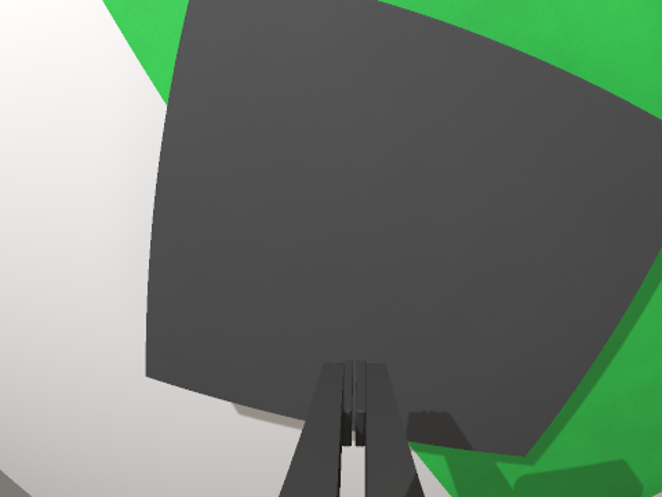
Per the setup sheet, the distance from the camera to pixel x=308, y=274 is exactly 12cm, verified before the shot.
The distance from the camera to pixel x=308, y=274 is 12cm.
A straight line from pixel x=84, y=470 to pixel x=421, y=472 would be 21cm long.
